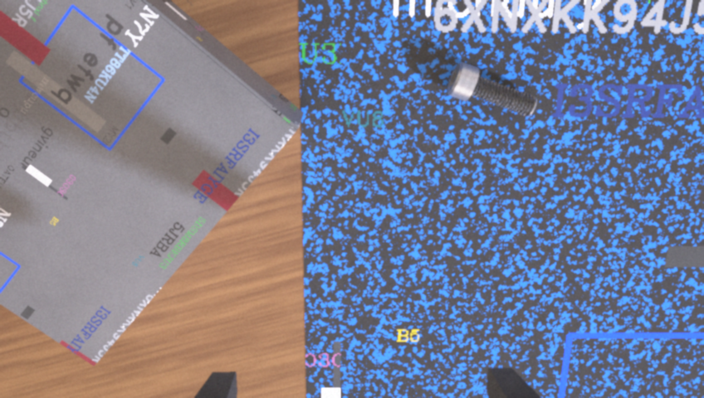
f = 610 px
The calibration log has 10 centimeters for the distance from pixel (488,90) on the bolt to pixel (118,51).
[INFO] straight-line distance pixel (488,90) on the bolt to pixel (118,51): 10 centimeters
